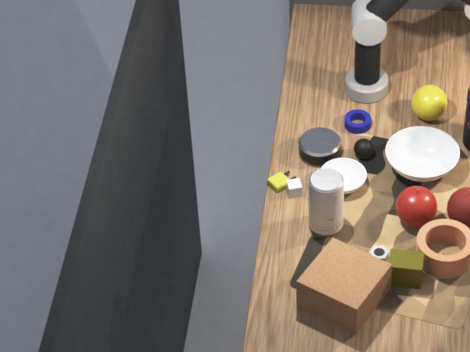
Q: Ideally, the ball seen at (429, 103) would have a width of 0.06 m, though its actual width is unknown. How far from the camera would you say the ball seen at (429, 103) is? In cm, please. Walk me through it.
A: Real size ≈ 7.1 cm
Opposite edges: (411, 102), (446, 102)
Size in the image = 446 - 411 = 35 px
Focal length ≈ 1380 px
Depth = focal length · real size / size in the image = 1380 · 7.1 / 35 = 279.9 cm
